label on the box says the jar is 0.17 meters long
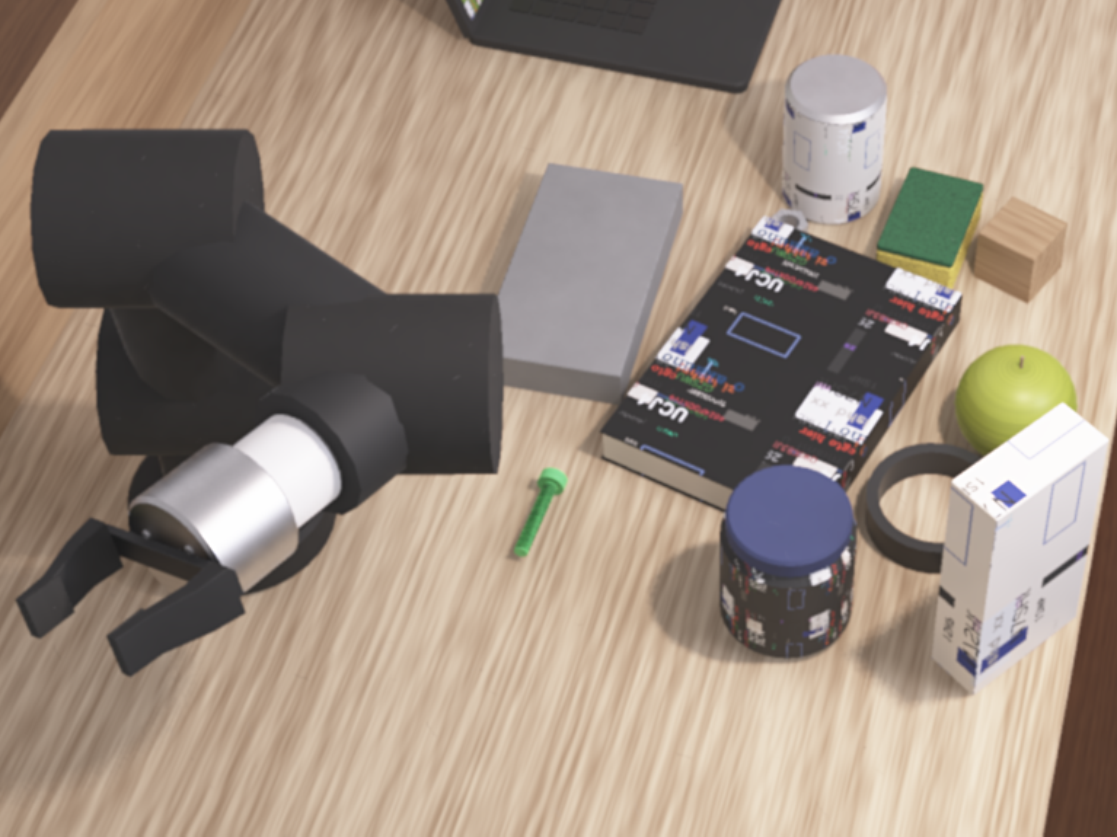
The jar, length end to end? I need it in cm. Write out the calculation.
Physical size ≈ 17.0 cm (given)
No estimate is needed, so the answer is 17.0 cm.
